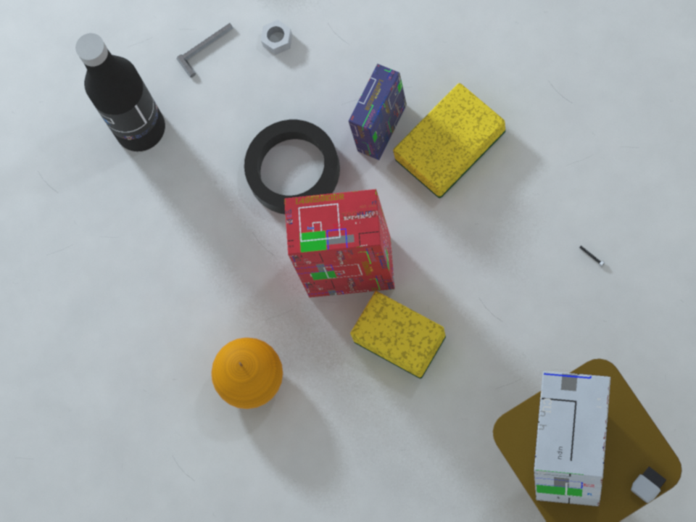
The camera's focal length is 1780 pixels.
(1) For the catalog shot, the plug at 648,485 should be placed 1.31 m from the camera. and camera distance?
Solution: 1.74 m.
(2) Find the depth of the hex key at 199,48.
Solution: 2.07 m.
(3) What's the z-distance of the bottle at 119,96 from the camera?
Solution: 1.91 m.
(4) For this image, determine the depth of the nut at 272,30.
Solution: 2.06 m.
